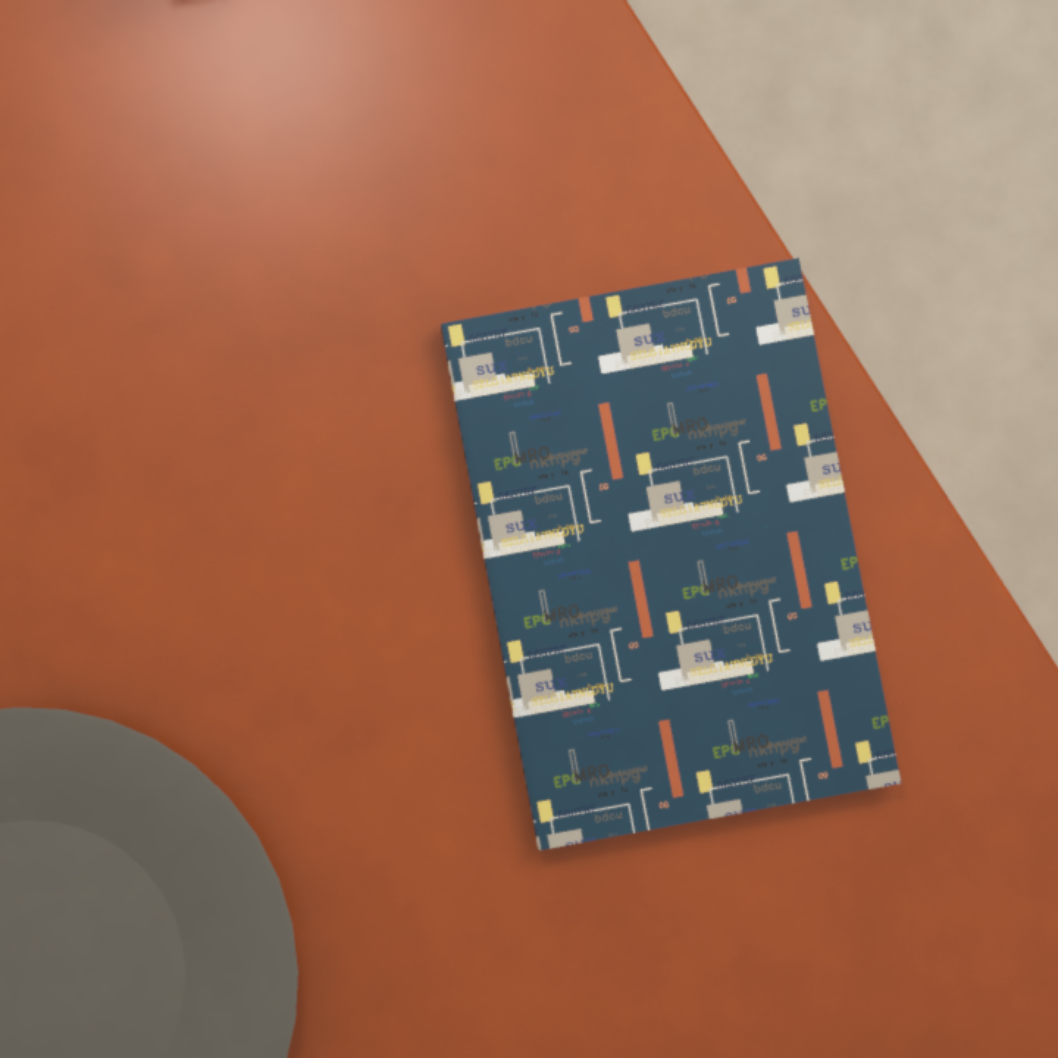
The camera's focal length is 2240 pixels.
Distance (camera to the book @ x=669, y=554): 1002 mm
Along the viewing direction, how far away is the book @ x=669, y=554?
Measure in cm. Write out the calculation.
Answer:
Depth = 100.2 cm (your figure)
There's nothing to calculate: the depth is 100.2 cm.
